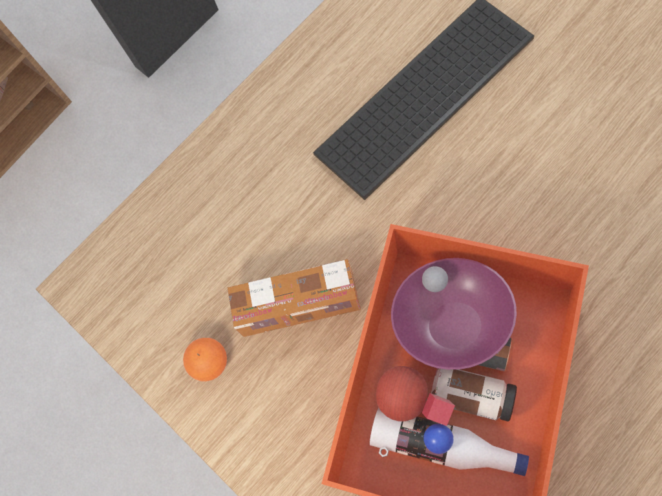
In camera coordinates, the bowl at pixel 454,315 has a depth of 120.9 centimetres.
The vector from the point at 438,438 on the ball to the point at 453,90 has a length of 62.4 centimetres.
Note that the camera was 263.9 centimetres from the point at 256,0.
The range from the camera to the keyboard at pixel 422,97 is 138.9 centimetres.
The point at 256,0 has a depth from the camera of 263.9 centimetres.
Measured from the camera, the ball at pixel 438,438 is 110.6 centimetres away.
